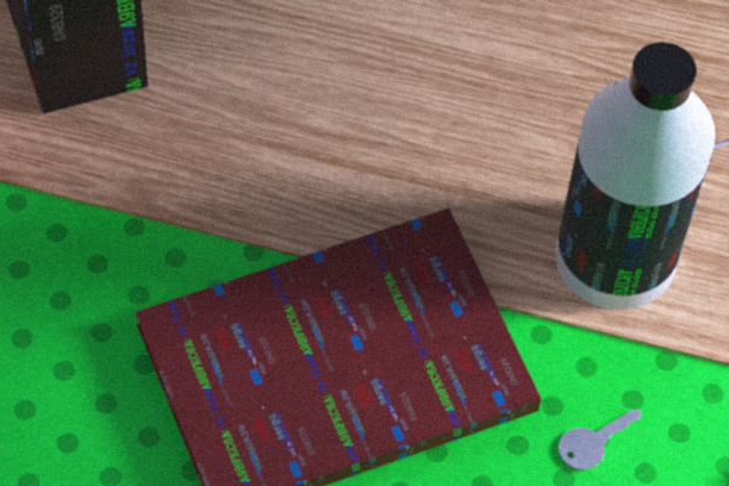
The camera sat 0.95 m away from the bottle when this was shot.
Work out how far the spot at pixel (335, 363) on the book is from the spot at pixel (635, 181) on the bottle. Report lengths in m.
It comes to 0.152 m.
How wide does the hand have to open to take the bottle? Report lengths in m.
0.051 m wide.
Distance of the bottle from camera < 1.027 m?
Yes.
